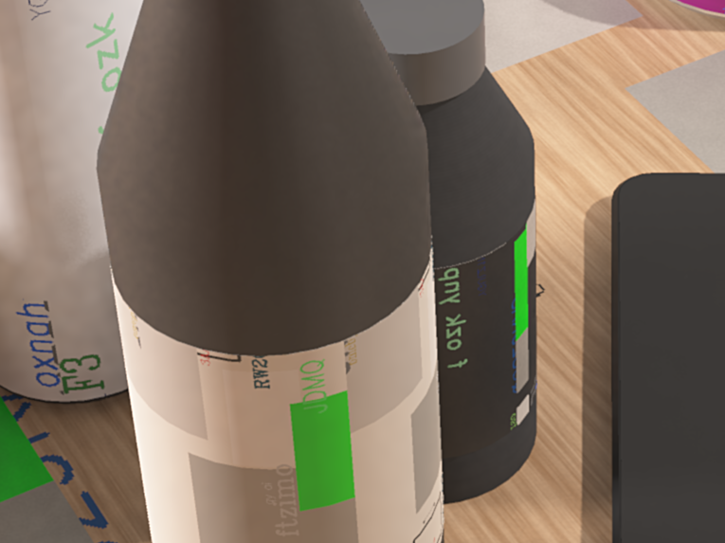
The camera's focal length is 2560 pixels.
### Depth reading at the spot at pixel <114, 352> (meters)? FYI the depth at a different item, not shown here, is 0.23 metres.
about 0.6 metres

